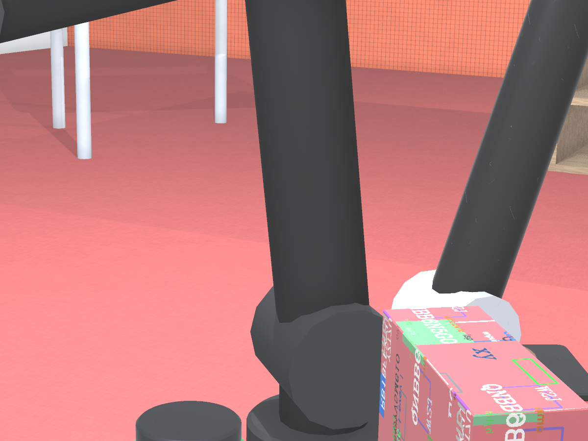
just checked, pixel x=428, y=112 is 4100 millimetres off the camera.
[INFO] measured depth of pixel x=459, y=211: 1103 millimetres.
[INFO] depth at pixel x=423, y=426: 852 millimetres.
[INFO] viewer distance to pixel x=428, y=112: 4100 millimetres.
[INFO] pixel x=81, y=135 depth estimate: 3143 millimetres.
